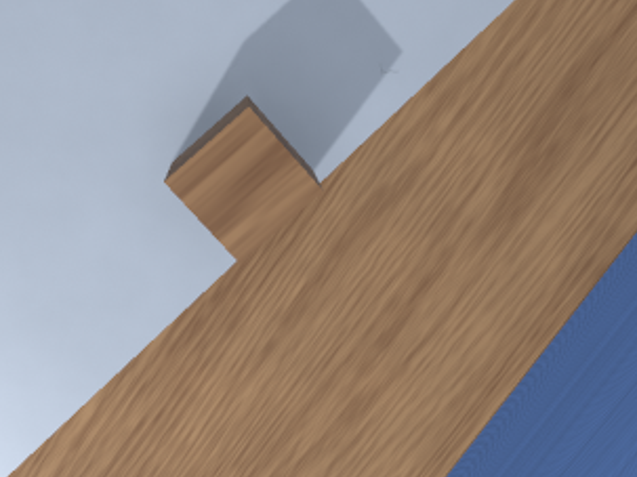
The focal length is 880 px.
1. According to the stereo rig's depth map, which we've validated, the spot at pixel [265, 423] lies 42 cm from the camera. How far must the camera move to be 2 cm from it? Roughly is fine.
40 cm
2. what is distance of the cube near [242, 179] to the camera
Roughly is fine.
34 cm
